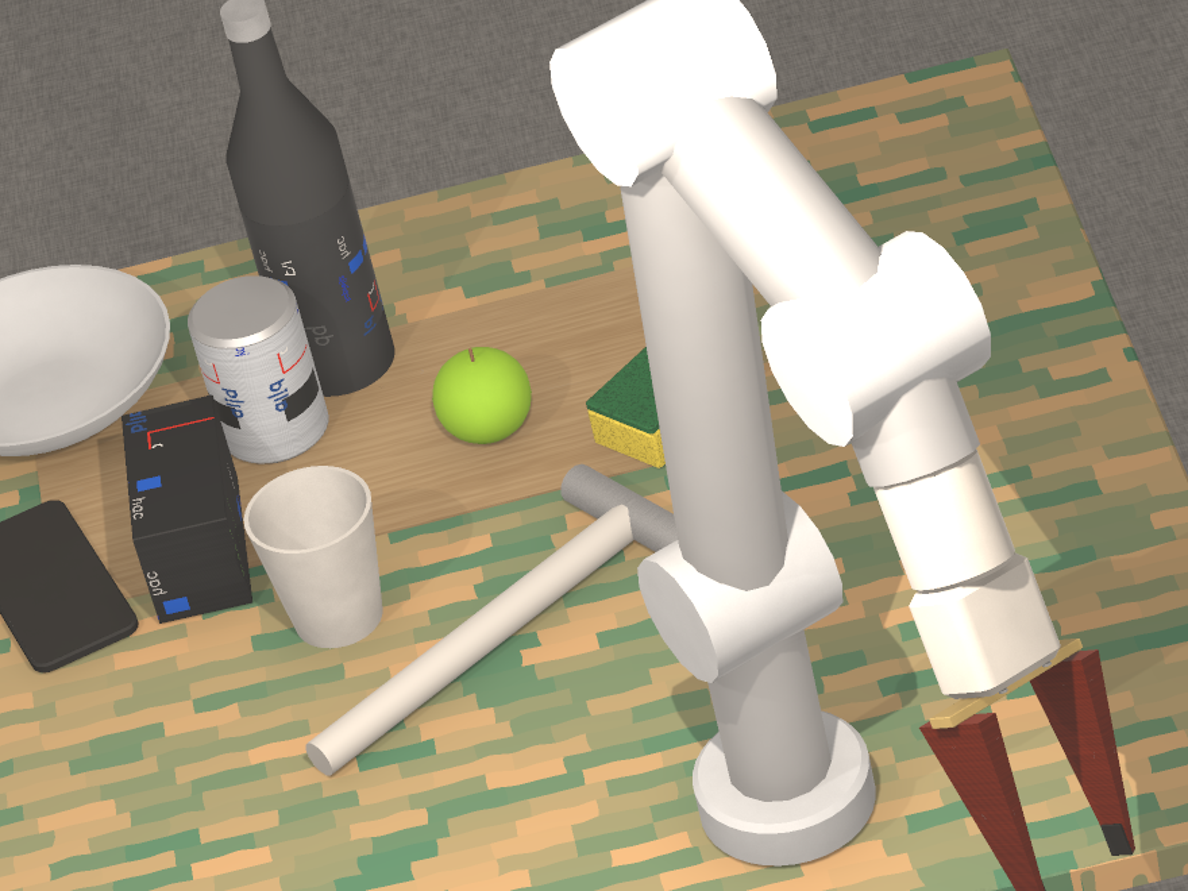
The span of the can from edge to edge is 0.07 meters.
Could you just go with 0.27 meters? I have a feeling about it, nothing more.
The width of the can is 0.07 meters.
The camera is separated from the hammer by 2.95 meters.
